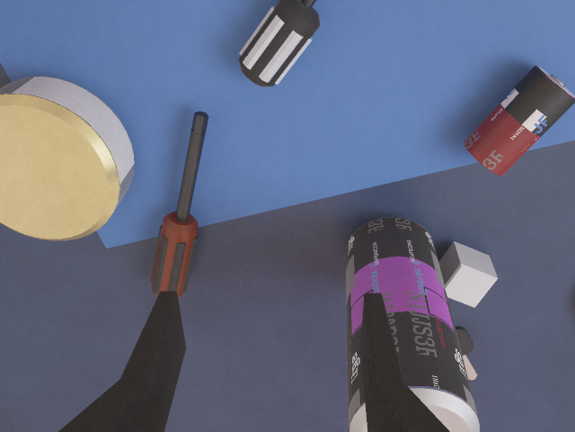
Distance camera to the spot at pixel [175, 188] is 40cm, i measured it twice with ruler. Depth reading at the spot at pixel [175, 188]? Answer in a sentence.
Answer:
No need to estimate: it's 40cm.
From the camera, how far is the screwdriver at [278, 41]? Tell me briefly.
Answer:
Depth: 31.4cm.
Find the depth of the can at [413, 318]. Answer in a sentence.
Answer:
The camera is 30.6cm from the can at [413, 318].
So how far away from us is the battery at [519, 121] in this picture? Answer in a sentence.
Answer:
The depth is 32.5cm.
